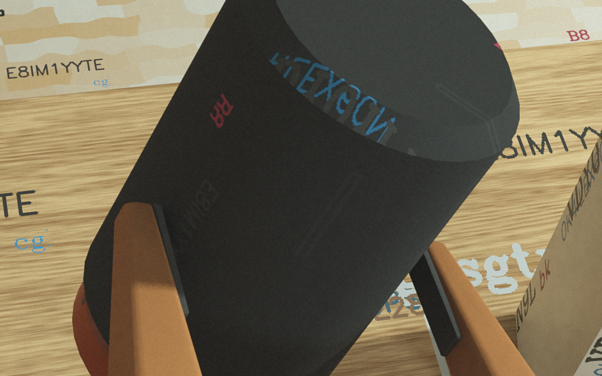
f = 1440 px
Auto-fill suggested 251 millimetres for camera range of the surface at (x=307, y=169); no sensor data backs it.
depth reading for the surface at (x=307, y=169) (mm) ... 340
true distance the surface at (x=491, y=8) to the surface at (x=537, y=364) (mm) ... 1037
